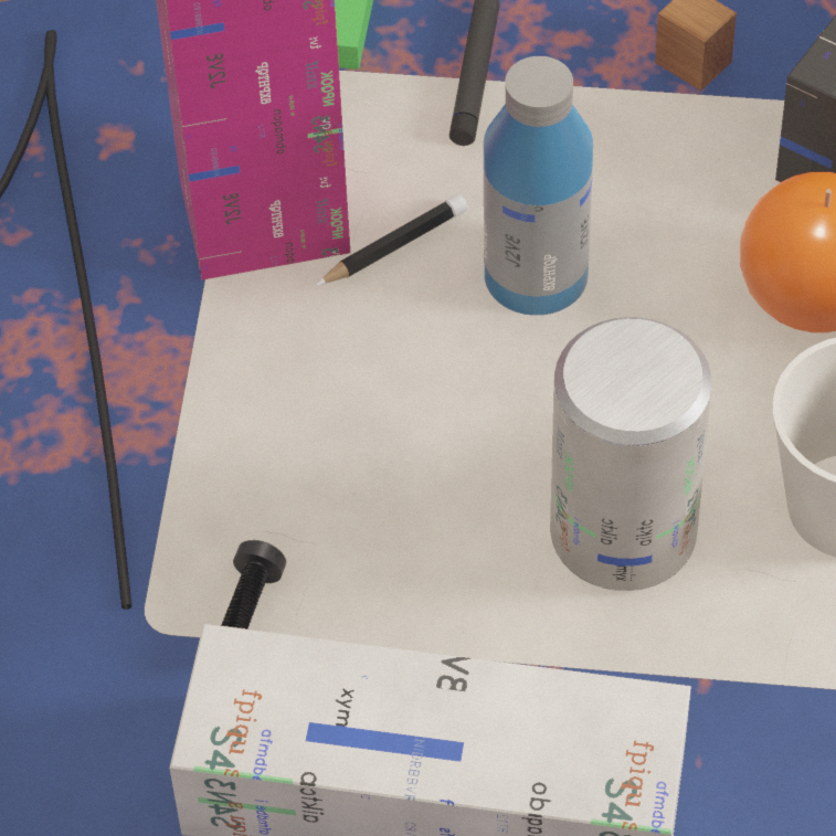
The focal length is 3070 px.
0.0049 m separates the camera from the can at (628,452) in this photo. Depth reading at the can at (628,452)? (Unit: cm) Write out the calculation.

0.0049 m can't be right, so I'll go by the picture.
Physical size ≈ 6.4 cm
Endpoints: (553, 451), (705, 455)
Size in pixels = √((705 - 553)² + (455 - 451)²) = 152 px
Distance from the camera = focal length × physical size / size in pixels = 3070 × 6.4 / 152 = 129.3 cm
